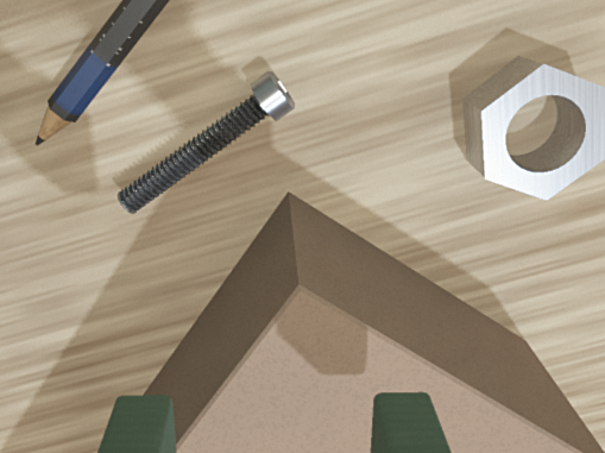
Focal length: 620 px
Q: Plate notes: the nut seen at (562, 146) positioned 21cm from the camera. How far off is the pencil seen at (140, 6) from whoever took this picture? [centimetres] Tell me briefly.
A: That's 18cm.
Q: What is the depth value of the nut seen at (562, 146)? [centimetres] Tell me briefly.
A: That's given as 21cm.
